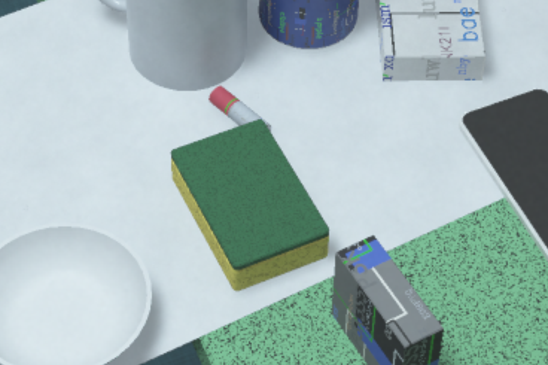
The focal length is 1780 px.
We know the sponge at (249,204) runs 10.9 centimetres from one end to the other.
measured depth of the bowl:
114.8 centimetres
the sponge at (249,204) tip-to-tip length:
10.9 centimetres
